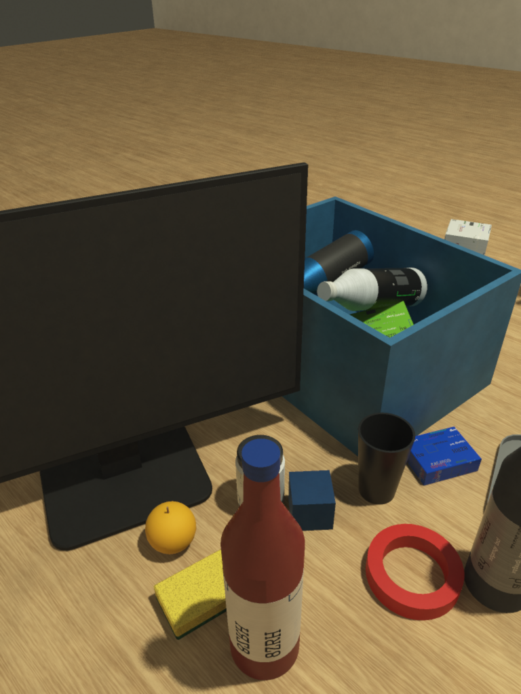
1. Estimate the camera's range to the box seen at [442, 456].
31 in
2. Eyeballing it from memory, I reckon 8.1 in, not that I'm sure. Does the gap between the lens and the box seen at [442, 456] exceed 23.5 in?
Yes
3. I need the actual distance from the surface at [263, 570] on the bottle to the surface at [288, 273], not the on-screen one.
14.7 in
